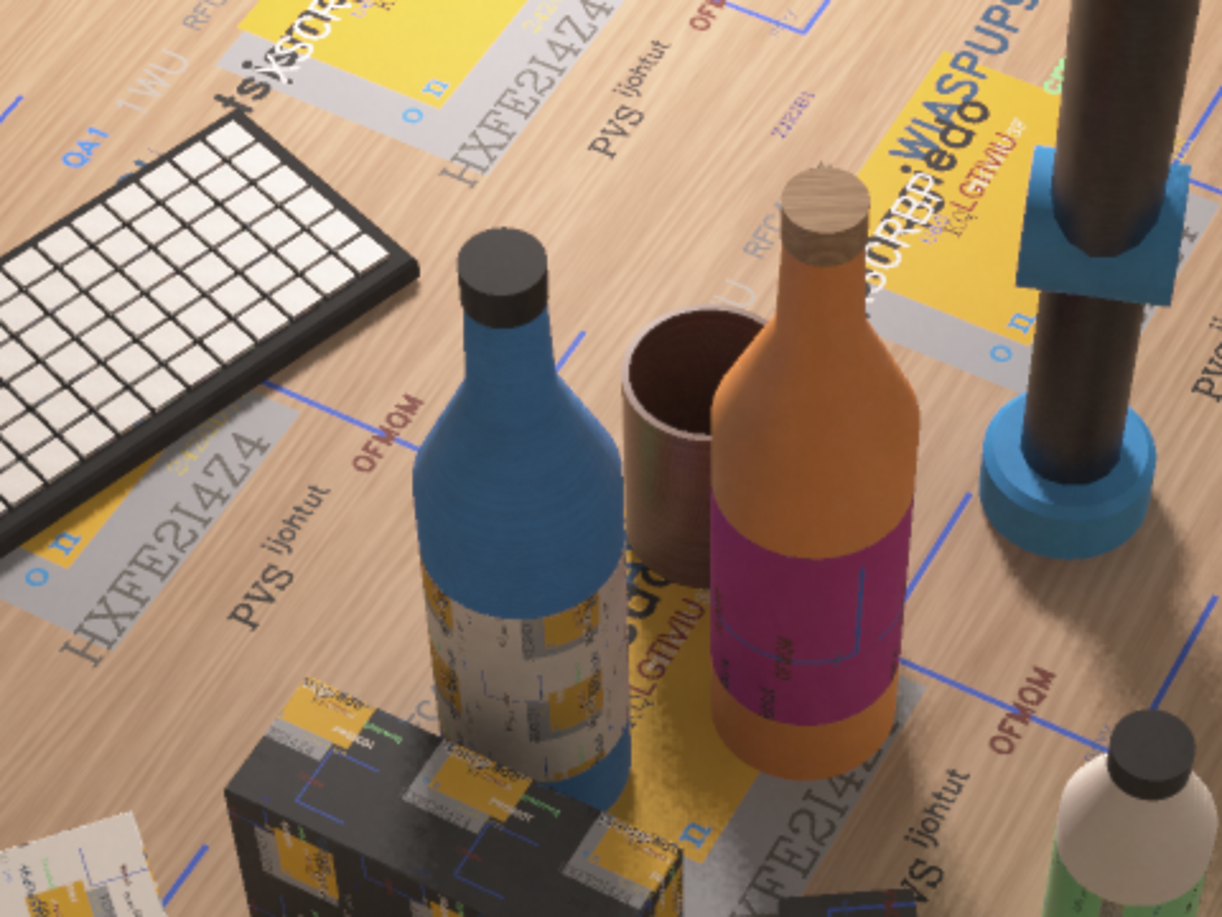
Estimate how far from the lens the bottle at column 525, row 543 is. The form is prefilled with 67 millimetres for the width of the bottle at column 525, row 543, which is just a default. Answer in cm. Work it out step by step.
Real span ≈ 7.3 cm
Edge pixels: (417, 524), (623, 517)
Apparent span = √((623 - 417)² + (524 - 517)²) = 206 px
Focal length ≈ 3330 px
Distance = focal length · real span / apparent span = 3330 · 7.3 / 206 = 118.0 cm
